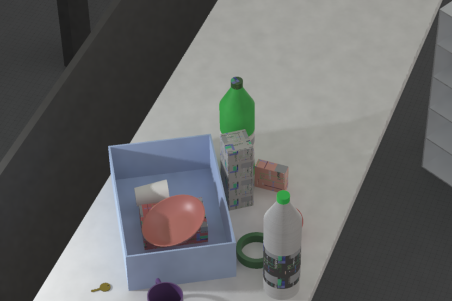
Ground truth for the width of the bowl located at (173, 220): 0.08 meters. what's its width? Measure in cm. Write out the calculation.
Physical span = 8.0 cm, as given
No estimate is needed, so the answer is 8.0 cm.
